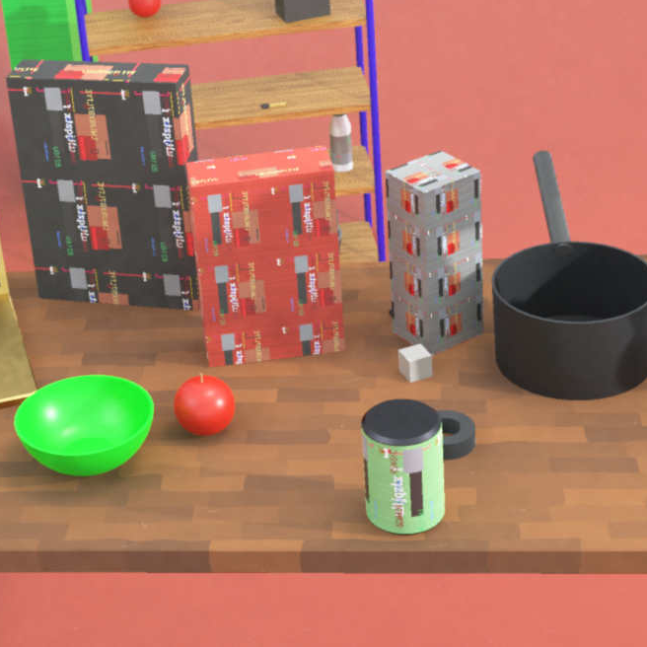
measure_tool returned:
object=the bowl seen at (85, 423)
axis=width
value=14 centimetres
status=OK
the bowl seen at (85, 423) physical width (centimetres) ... 14
